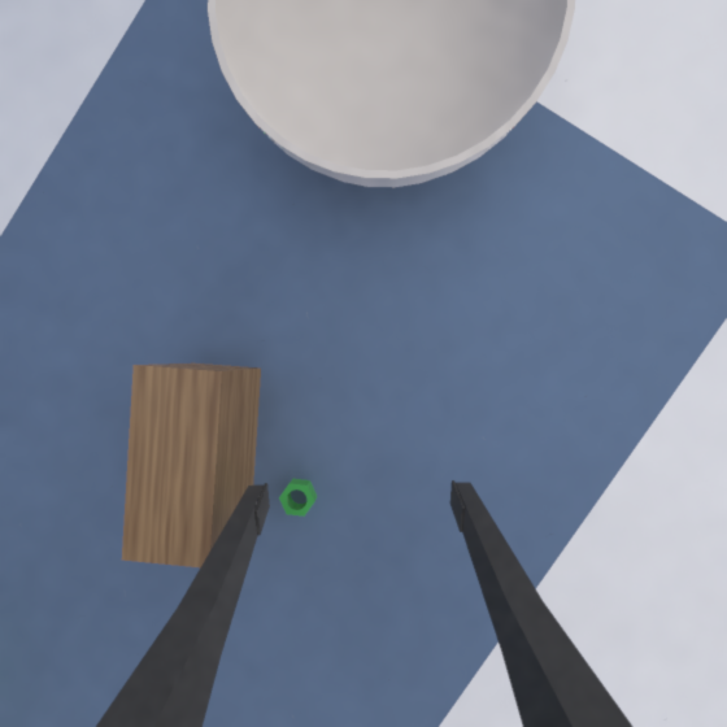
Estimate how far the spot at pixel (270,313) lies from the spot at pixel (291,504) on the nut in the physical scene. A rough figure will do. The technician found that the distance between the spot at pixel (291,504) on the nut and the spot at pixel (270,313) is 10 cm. 10 cm
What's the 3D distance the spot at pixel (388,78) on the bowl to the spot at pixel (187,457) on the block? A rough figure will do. 20 cm
